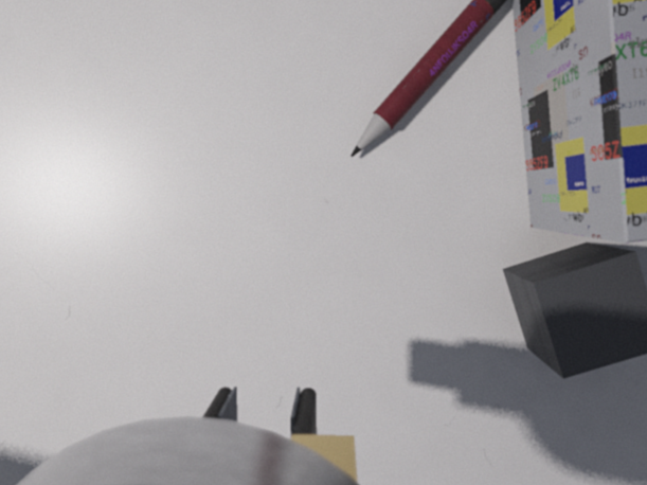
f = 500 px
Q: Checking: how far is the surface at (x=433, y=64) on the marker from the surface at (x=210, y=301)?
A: 16.2 centimetres
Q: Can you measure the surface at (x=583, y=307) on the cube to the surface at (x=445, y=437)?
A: 10.2 centimetres
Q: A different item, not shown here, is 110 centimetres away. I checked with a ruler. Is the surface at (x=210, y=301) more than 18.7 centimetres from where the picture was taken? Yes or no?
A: Yes
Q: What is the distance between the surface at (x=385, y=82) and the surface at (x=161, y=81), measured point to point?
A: 11.3 centimetres
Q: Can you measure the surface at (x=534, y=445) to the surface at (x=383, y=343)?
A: 9.5 centimetres
